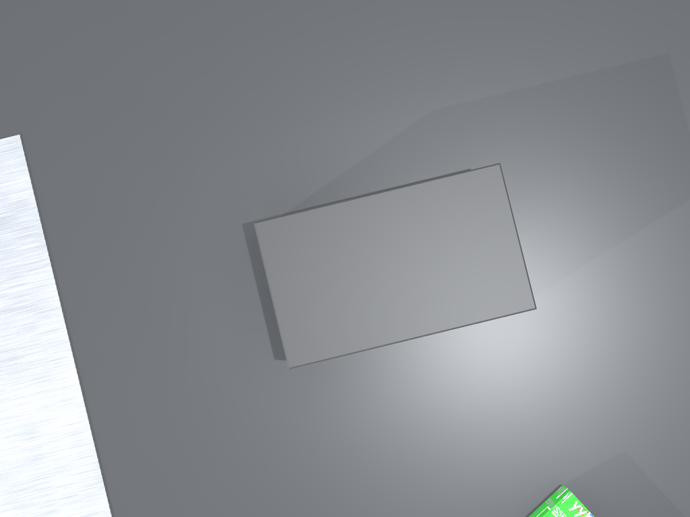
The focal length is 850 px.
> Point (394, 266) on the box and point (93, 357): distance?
Approximately 16.5 cm
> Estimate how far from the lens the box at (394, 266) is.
Approximately 39.3 cm
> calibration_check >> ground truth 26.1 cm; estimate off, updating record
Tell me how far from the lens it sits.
26.1 cm
